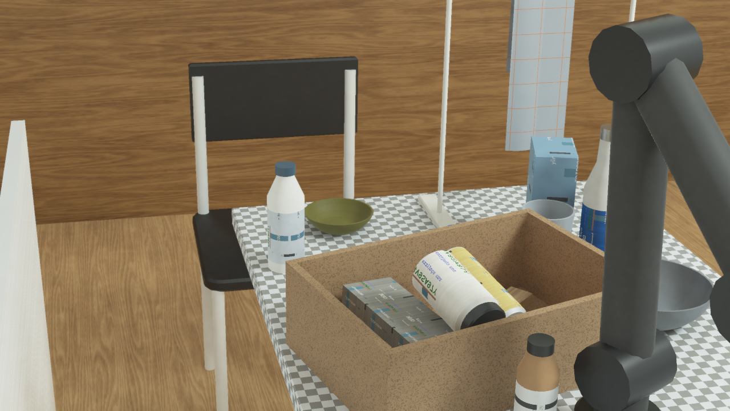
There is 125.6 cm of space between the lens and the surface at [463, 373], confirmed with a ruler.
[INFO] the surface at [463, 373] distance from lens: 125.6 cm.
